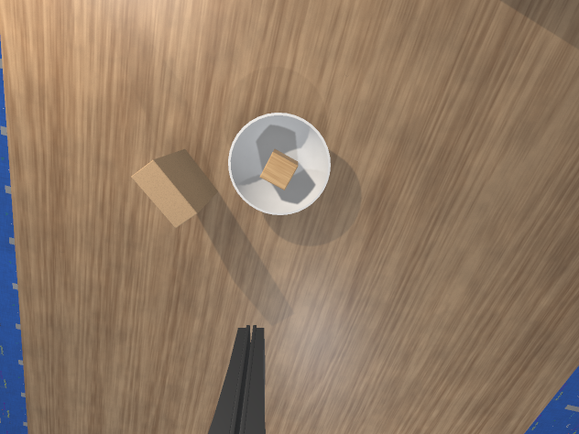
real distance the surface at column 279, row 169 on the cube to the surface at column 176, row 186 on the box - 12.3 centimetres
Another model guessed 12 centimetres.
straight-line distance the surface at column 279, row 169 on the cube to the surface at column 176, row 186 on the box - 12.3 centimetres
